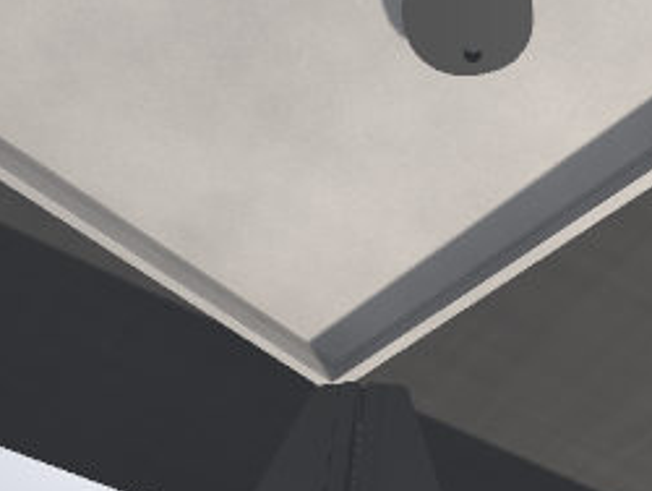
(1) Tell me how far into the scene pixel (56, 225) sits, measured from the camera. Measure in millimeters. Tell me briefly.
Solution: 221 millimetres from the camera.
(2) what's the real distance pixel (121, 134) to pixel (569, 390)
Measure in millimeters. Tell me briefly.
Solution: Around 135 millimetres.
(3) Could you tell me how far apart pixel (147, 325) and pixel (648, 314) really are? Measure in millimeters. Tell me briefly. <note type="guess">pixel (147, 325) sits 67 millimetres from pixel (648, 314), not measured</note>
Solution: 132 millimetres or so.
